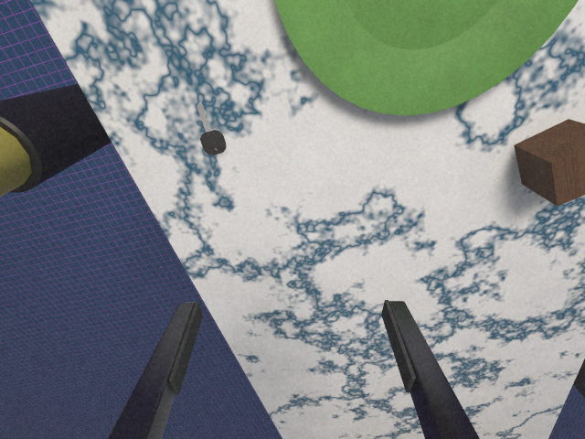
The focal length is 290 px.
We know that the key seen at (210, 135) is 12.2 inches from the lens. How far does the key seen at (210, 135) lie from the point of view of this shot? 12.2 inches
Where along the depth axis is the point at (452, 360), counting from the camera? 20.7 inches
